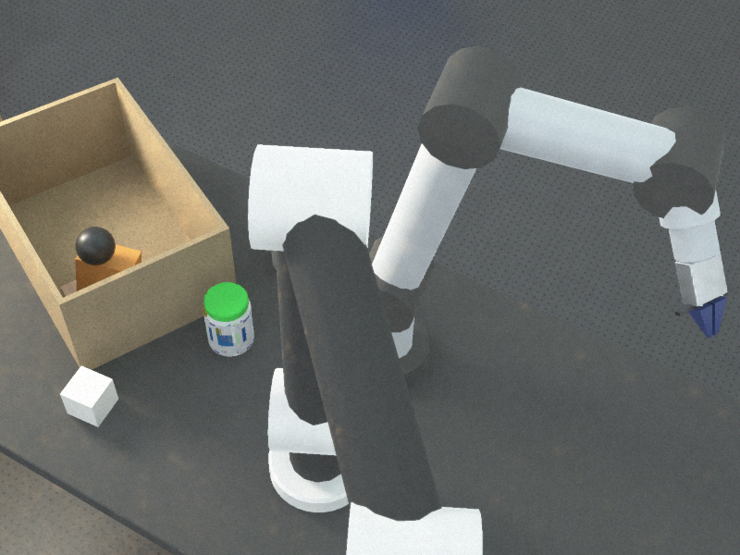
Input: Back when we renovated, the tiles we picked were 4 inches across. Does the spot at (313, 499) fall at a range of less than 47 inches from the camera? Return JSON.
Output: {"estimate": false}
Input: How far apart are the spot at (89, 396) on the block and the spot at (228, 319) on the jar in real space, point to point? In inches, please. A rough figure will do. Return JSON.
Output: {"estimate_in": 9}
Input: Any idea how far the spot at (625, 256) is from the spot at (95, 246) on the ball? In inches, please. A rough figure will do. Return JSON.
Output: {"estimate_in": 59}
